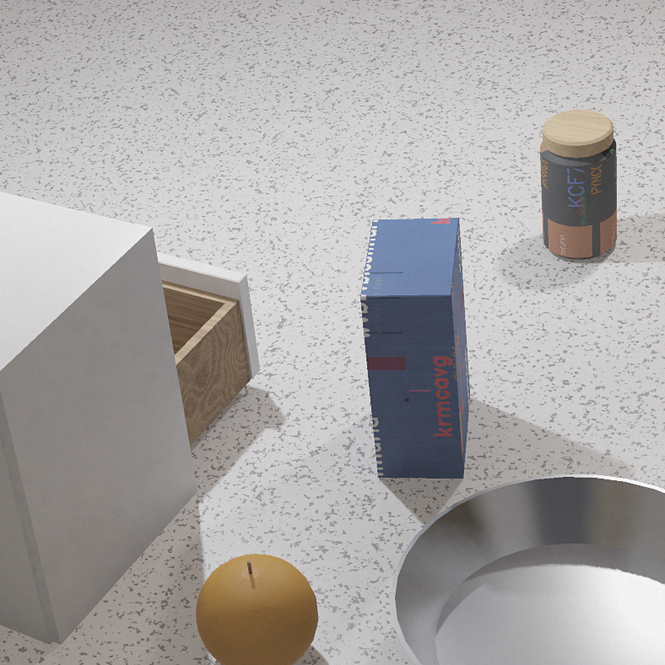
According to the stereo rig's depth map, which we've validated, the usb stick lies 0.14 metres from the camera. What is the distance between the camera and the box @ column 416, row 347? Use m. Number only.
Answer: 1.37
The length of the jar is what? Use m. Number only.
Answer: 0.13
